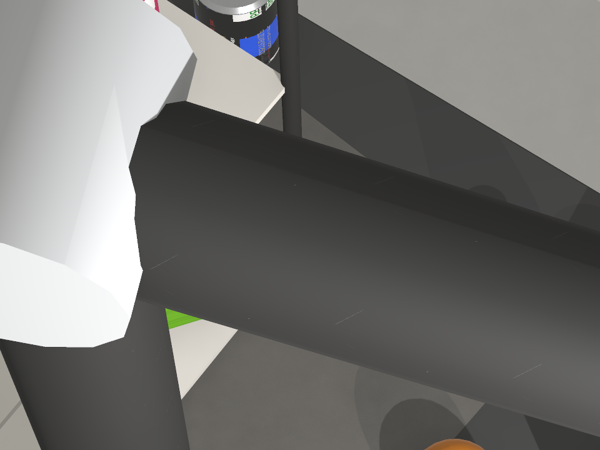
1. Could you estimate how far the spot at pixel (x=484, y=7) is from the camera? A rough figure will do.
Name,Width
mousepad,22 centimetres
approximately 248 centimetres
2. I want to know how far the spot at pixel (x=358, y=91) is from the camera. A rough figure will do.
approximately 168 centimetres
